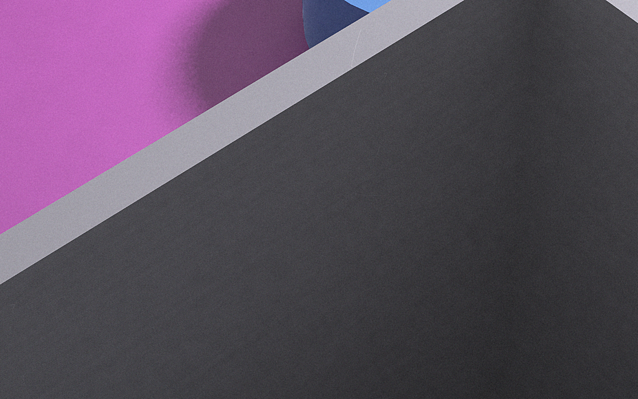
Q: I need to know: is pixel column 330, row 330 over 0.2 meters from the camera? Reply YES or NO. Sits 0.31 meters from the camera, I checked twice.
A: YES
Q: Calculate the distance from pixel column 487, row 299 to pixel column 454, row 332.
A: 0.01 meters
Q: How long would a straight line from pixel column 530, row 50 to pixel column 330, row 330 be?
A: 0.062 meters
